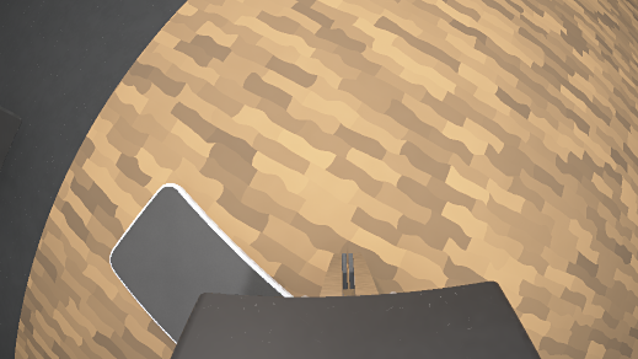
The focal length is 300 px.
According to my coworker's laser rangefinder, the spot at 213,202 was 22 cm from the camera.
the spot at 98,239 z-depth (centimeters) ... 21.3
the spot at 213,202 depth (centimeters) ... 22
